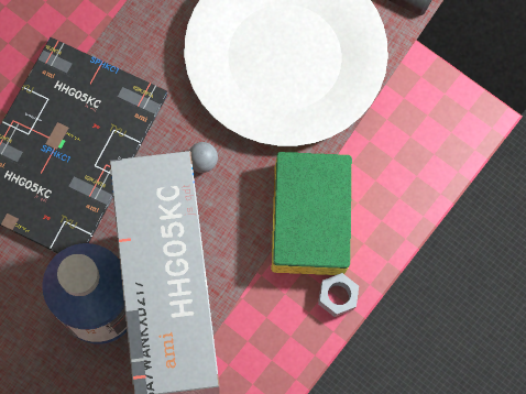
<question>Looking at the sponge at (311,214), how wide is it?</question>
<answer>~67 millimeters</answer>
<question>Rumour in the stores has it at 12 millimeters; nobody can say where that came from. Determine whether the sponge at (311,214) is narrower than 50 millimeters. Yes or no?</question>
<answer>No</answer>
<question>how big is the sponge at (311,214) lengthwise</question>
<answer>~106 millimeters</answer>
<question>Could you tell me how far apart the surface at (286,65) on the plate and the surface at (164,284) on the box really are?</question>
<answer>~334 millimeters</answer>
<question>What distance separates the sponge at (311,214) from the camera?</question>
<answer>~862 millimeters</answer>
